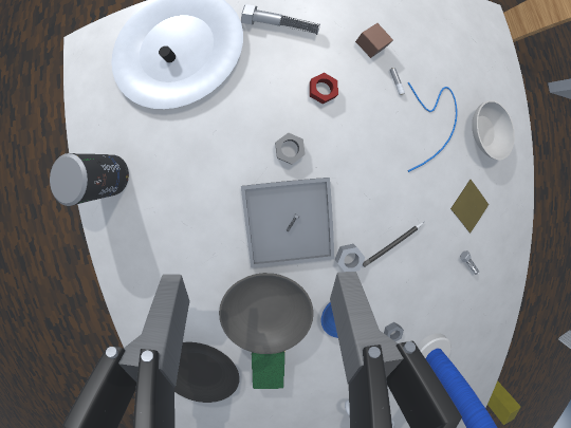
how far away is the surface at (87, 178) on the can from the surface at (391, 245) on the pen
17.5 inches
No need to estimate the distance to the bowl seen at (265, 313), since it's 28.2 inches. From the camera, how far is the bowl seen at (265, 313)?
28.2 inches
